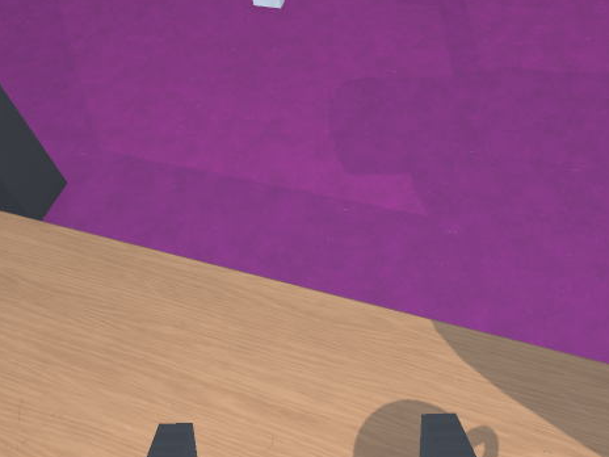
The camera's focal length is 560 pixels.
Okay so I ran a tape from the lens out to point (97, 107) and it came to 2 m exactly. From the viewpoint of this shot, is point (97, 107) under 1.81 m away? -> no
